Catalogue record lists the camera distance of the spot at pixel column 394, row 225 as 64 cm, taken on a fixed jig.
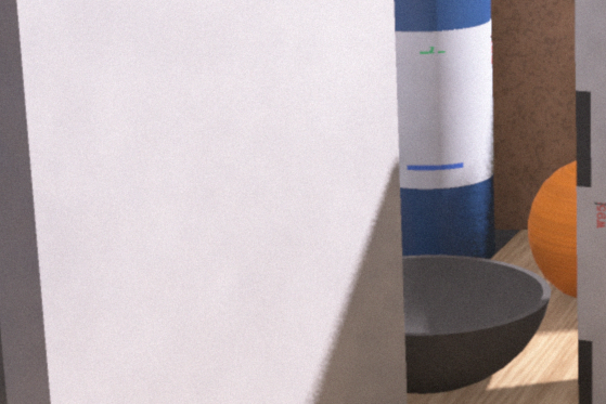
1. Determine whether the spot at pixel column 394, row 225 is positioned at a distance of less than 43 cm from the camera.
Nope
